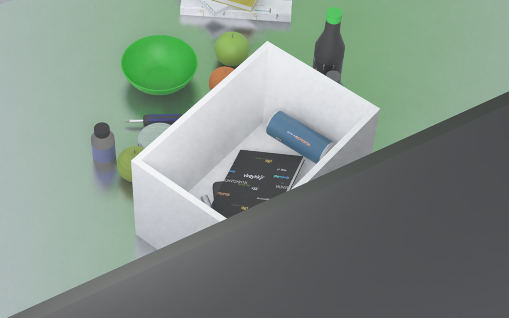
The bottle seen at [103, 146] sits 7.4ft from the camera.
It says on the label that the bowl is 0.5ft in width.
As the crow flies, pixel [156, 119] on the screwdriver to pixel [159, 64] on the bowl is 0.5ft.
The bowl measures 0.5ft across.
